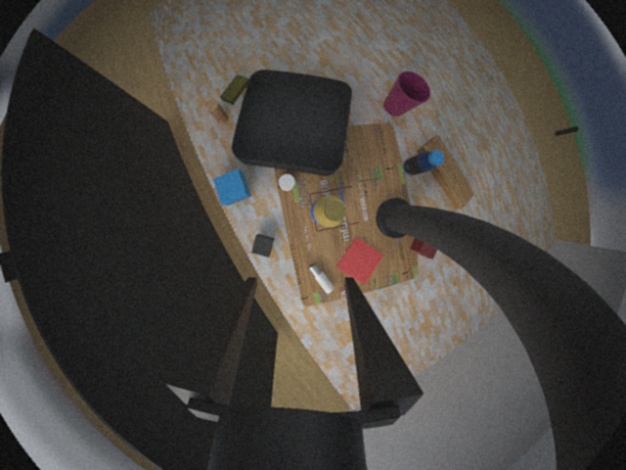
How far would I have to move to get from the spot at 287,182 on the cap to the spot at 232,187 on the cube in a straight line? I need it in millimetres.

About 109 millimetres.

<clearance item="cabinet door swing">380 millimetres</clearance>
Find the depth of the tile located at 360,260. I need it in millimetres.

483 millimetres, roughly.

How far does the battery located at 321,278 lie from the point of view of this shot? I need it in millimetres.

Around 462 millimetres.

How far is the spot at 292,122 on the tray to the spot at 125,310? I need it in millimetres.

I'd say 577 millimetres.

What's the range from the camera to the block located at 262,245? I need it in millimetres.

432 millimetres or so.

